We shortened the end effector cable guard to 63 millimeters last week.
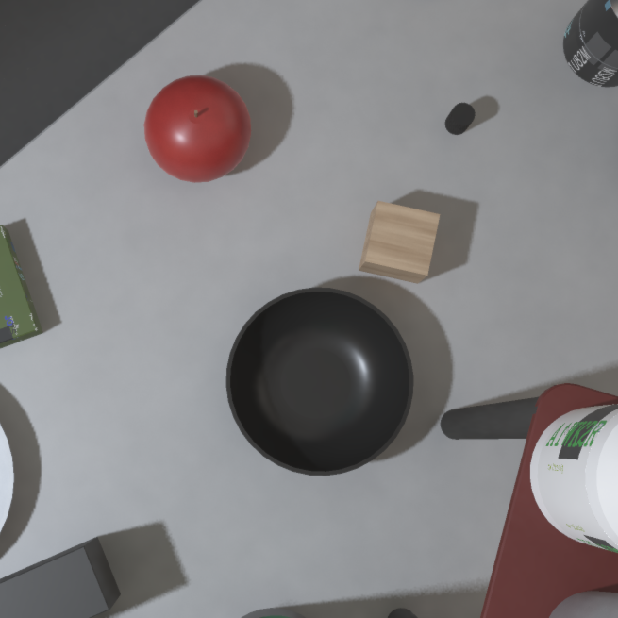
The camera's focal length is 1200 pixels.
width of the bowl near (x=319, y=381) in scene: 132 millimeters
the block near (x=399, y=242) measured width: 49 millimeters
